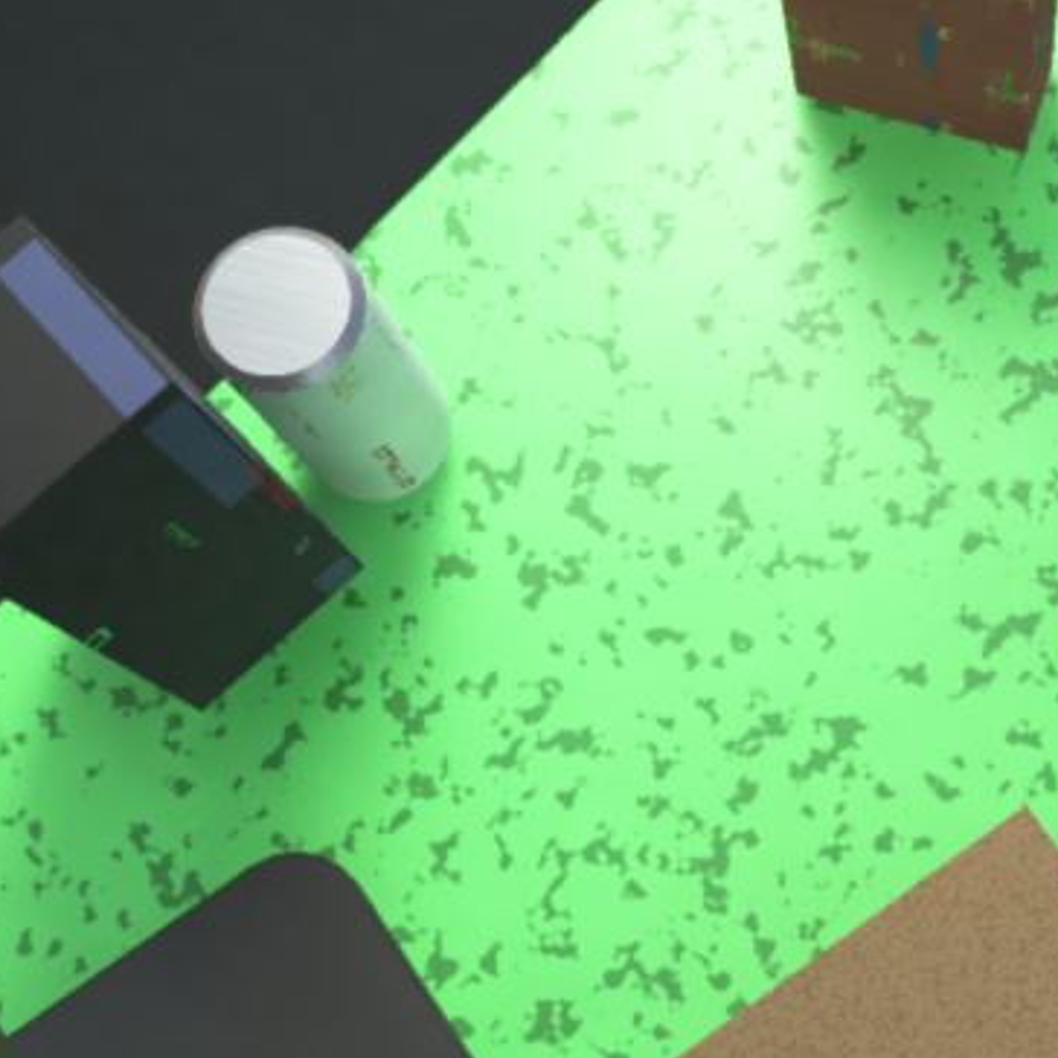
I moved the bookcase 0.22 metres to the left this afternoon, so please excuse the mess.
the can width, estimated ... 0.052 metres.
